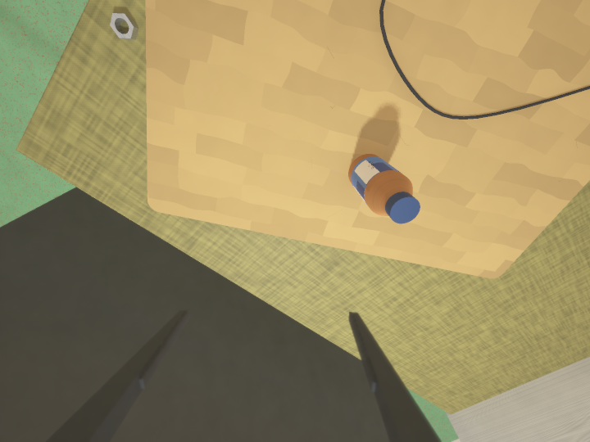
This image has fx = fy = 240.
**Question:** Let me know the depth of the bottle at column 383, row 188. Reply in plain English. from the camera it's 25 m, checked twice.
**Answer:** About 25.2 cm, going by the photo. Is 25 m a typo?

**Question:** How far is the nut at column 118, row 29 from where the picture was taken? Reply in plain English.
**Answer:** The nut at column 118, row 29 sits about 23.9 cm away.

